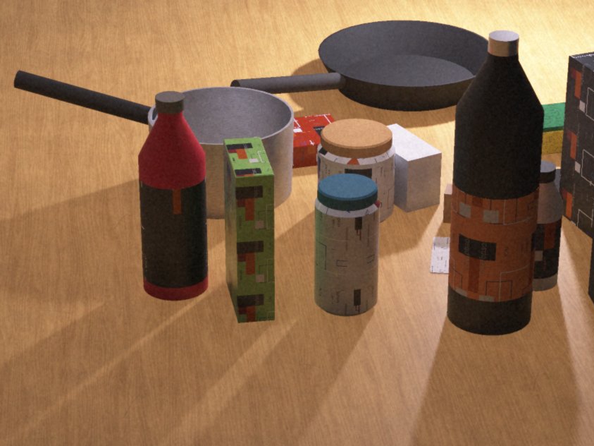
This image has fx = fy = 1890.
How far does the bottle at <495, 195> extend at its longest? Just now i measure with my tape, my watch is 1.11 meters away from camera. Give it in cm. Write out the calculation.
Distance ~ 189.2 cm
Edge pixels: (490, 335), (503, 30)
Size in pixels = sqrt((503 - 490)**2 + (335 - 30)**2) = 305 px
True size = distance * size in pixels / focal length = 189.2 * 305 / 1890 = 30.5 cm
